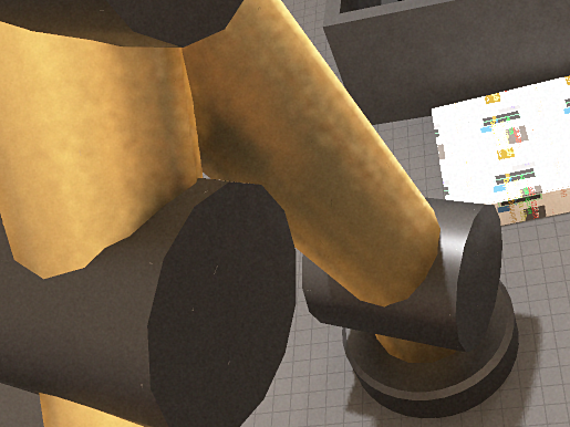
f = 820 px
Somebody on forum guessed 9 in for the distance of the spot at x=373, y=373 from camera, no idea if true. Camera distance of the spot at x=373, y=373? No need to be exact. 22 in
